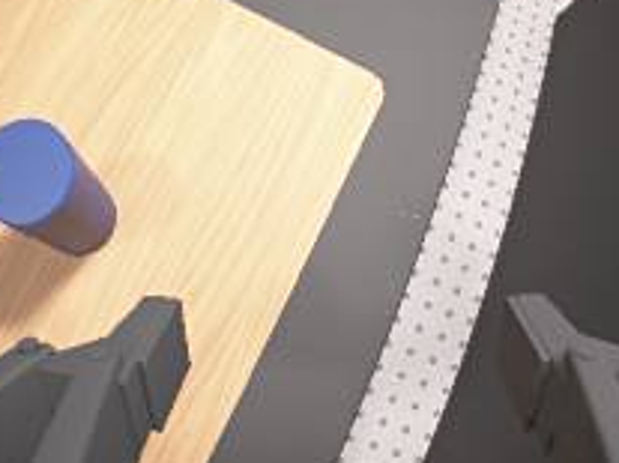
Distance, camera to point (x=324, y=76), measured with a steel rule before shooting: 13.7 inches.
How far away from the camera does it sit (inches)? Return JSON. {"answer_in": 13.7}
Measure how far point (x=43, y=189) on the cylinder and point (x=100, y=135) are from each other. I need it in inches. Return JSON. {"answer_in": 4.8}
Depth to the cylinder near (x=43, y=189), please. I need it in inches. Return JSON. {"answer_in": 8.1}
